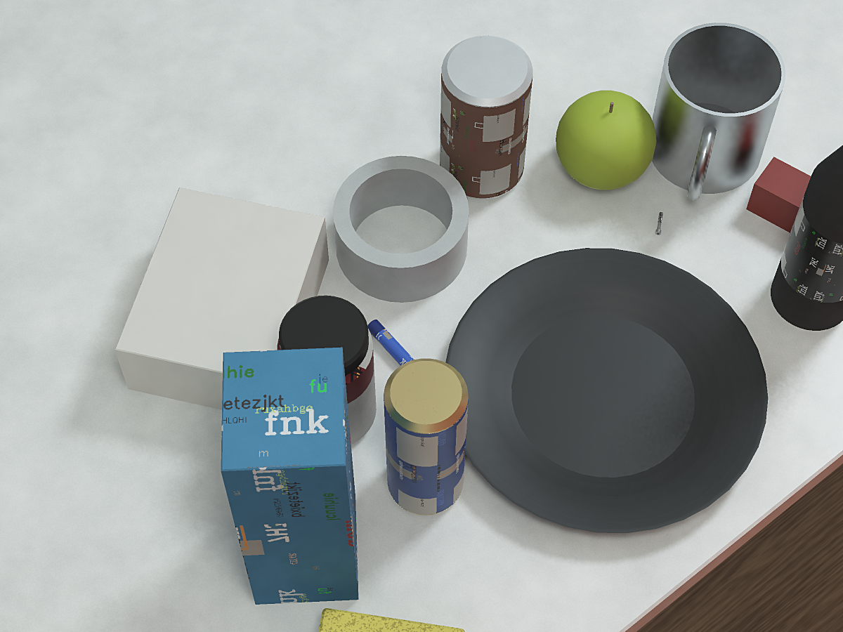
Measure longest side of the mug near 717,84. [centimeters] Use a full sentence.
The longest visible dimension of the mug near 717,84 is 13 centimeters.
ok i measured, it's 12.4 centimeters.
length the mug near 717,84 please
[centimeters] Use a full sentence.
Along its longest axis, the mug near 717,84 measures 12.4 centimeters.
